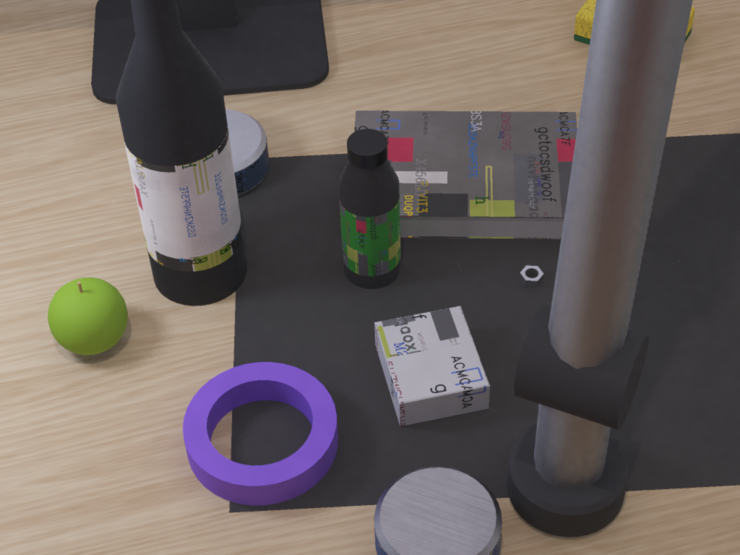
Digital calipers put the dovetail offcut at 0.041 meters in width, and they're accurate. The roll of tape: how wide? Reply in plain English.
The roll of tape measures 0.108 meters across.
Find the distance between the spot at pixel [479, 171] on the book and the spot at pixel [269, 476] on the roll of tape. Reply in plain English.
The vector from the spot at pixel [479, 171] on the book to the spot at pixel [269, 476] on the roll of tape has a length of 0.341 meters.
